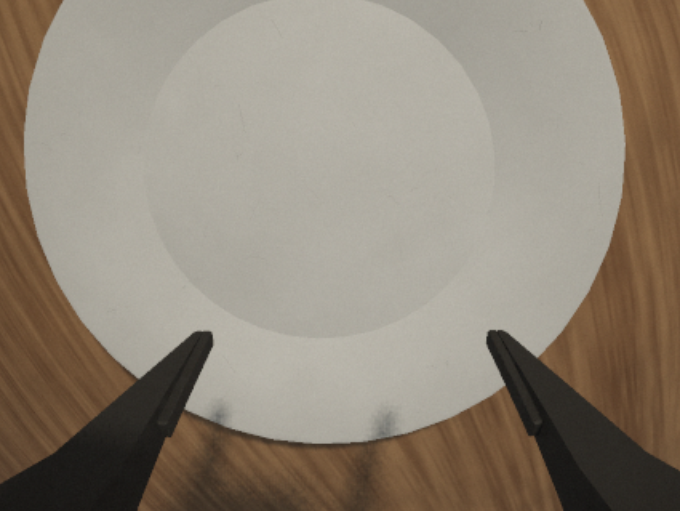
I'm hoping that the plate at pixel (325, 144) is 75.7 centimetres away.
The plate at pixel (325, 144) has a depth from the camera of 18 centimetres.
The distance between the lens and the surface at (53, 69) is 15.4 centimetres.
